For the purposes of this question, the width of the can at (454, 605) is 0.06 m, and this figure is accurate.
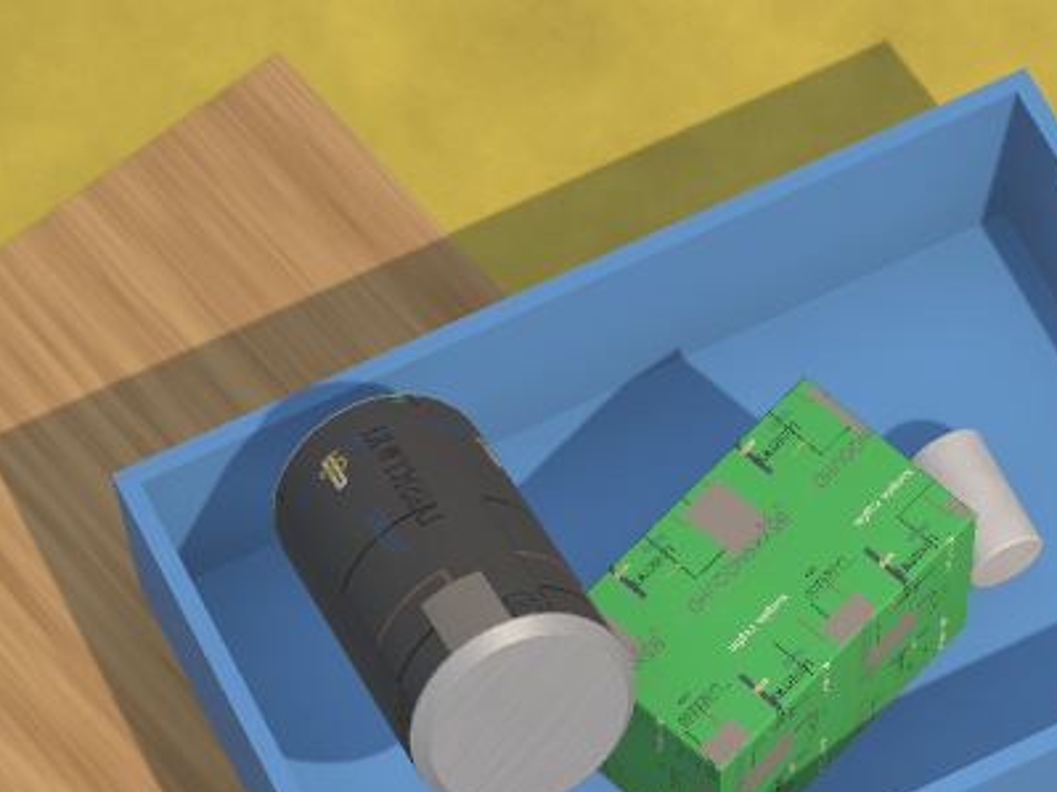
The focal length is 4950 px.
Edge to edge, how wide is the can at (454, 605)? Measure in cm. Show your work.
Actual size ≈ 6.0 cm (given)
So the width is 6.0 cm.
